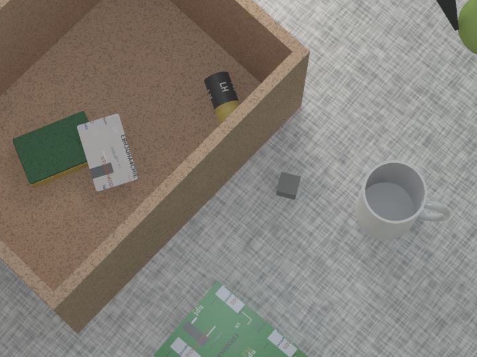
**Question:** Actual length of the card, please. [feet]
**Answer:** 0.3 ft

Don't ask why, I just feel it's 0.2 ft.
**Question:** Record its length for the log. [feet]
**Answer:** 0.3 ft

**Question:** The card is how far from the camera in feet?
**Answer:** 5.4 ft

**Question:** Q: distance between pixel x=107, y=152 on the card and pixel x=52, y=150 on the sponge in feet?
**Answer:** 0.2 ft

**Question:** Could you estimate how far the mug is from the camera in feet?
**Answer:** 5.5 ft

